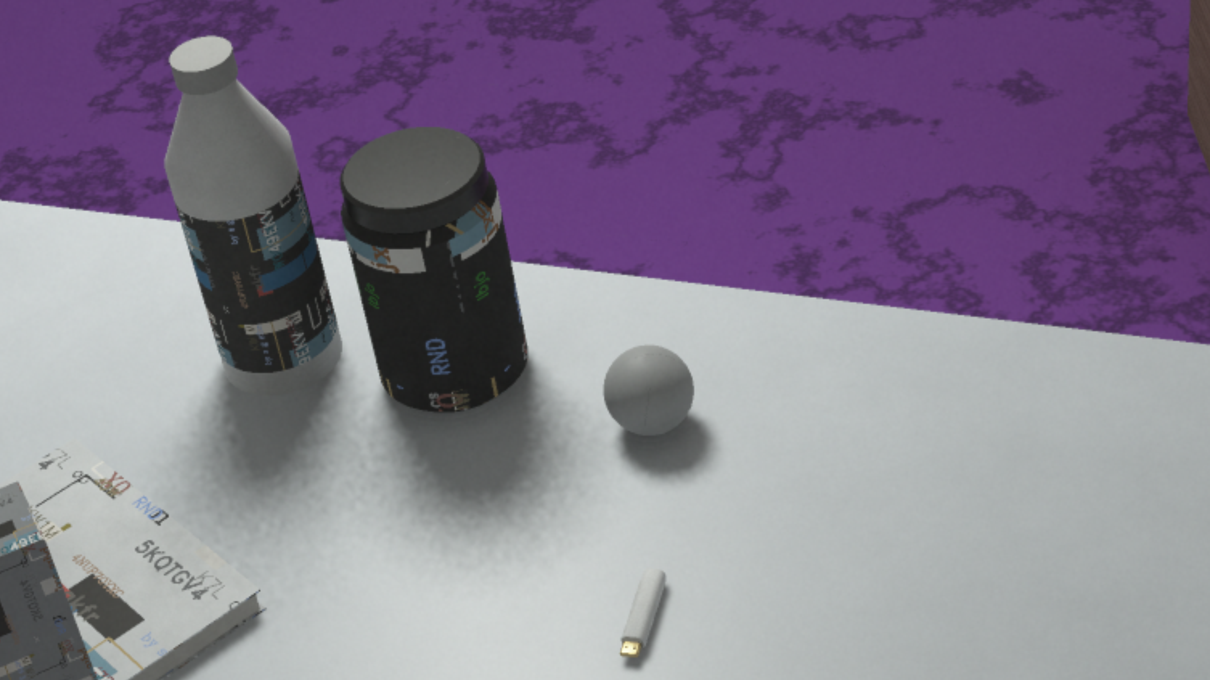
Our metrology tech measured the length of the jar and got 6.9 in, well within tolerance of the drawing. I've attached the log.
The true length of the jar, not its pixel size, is 6.9 in.
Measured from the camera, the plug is 52.9 in away.
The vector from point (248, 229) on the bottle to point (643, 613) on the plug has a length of 13.5 in.
